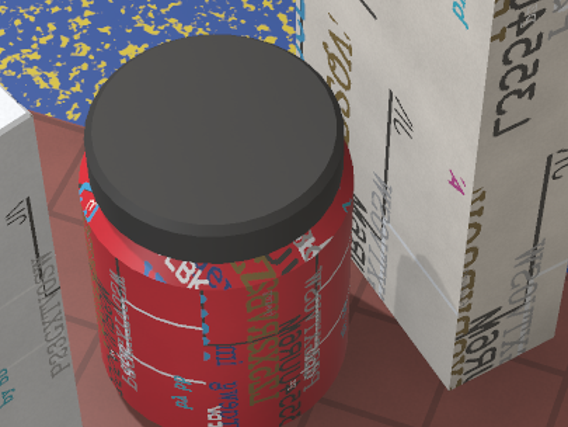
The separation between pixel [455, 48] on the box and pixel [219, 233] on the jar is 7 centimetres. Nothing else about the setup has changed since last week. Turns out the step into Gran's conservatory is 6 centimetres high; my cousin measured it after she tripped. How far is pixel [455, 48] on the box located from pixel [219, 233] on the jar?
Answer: Straight line: 7 centimetres.
